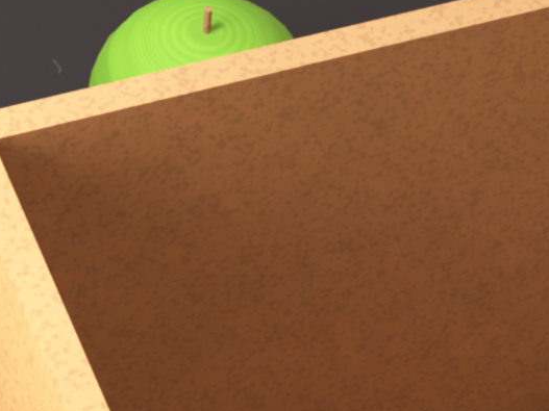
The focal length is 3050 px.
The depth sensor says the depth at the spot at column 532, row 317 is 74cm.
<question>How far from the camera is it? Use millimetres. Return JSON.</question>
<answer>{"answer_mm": 740}</answer>
